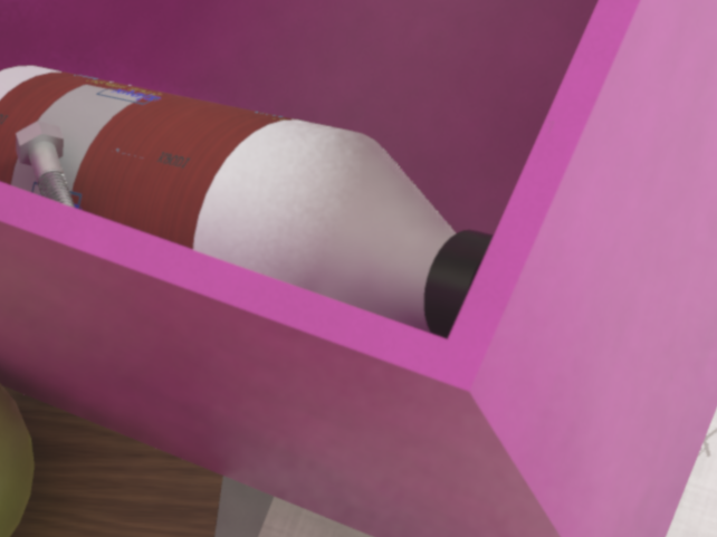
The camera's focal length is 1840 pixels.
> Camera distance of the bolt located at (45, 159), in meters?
0.51 m
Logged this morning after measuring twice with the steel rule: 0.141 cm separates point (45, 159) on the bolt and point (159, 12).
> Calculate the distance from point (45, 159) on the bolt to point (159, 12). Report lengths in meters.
It looks closer to 0.141 m, so I'd double-check that 0.141 cm.
